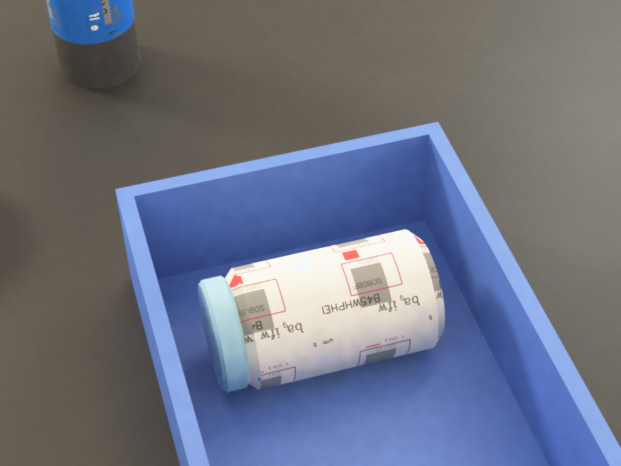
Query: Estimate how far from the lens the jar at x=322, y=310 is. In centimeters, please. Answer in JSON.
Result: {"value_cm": 71.1}
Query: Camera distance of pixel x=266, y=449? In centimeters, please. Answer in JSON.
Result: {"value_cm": 72.1}
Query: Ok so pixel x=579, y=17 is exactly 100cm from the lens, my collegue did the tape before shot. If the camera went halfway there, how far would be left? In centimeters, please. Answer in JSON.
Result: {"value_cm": 50}
